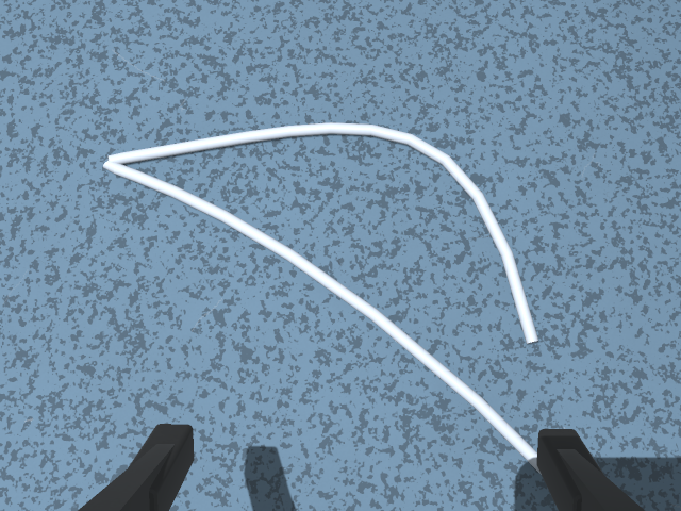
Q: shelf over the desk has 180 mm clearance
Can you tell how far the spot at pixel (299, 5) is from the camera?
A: 275 mm
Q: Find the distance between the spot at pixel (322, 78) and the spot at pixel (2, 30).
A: 116 mm
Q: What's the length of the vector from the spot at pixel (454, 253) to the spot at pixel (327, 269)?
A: 42 mm
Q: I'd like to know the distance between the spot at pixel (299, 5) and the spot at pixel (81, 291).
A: 125 mm
